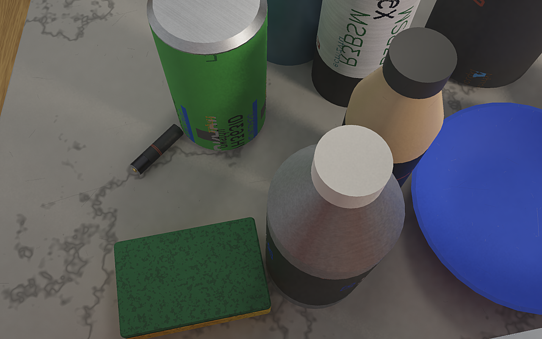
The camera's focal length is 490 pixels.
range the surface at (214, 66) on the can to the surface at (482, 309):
230 millimeters
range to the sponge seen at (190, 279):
297 millimeters
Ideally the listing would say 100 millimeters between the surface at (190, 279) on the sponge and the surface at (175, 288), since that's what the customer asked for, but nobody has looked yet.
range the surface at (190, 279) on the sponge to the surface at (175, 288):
10 millimeters
